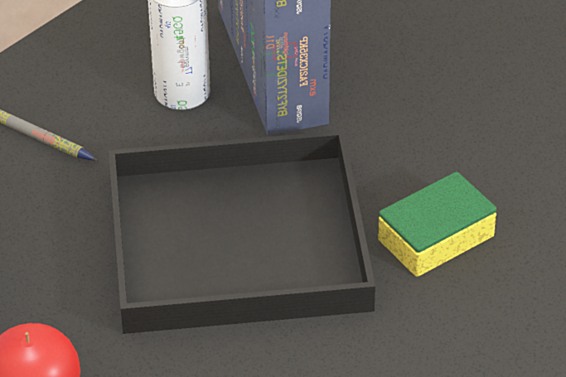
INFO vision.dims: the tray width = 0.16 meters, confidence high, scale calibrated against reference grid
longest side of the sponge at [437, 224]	0.07 meters
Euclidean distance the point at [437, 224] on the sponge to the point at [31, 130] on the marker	0.3 meters
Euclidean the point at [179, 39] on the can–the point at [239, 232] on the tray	0.14 meters
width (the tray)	0.16 meters
